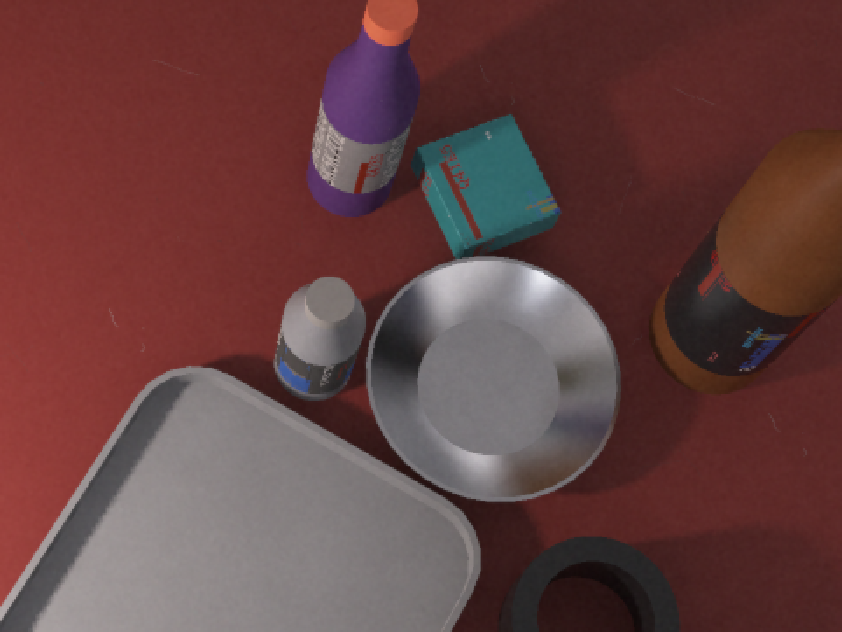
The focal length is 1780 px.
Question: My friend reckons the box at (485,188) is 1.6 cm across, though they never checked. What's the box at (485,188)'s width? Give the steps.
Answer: Depth ≈ 122.7 cm
Endpoints: (435, 211), (535, 163)
Size in the image = √((535 − 435)² + (211 − 163)²) = 111 px
Actual size = depth × size in the image / focal length = 122.7 × 111 / 1780 = 7.7 cm
